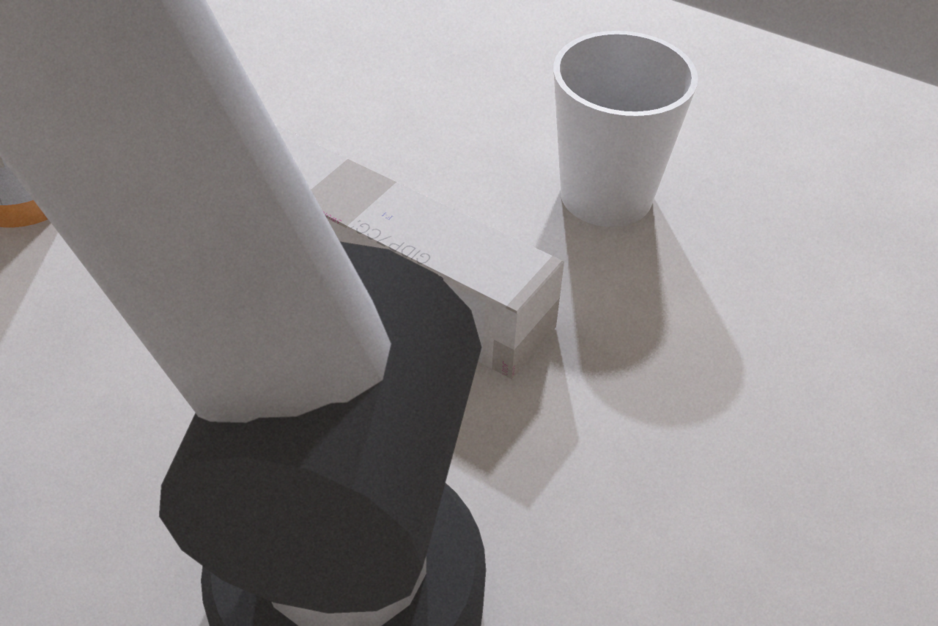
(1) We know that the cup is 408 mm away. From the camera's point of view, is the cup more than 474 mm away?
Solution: No.
